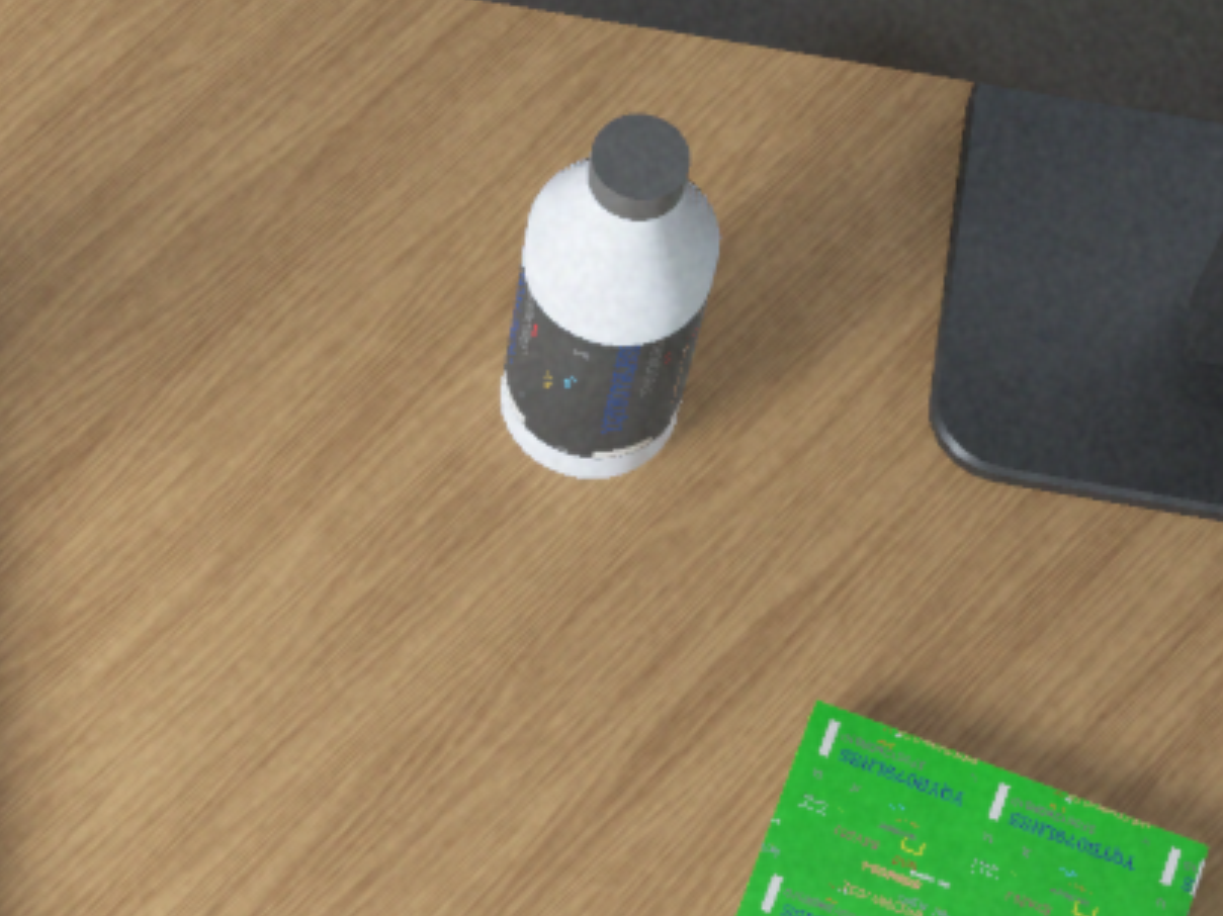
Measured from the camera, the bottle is 46.3 inches away.
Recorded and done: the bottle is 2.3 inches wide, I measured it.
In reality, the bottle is 2.3 inches wide.
